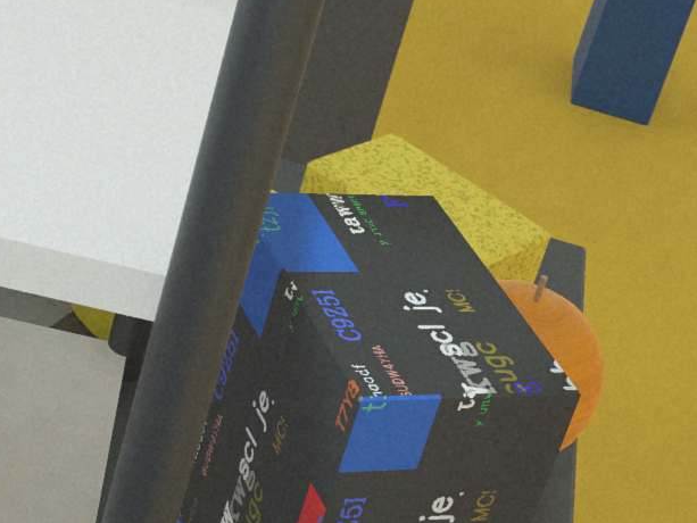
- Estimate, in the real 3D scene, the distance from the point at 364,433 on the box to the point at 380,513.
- Just about 2.9 centimeters.
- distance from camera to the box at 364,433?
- 53.7 centimeters, roughly.
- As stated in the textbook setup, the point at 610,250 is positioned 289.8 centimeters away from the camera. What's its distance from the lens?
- It's 289.8 centimeters.
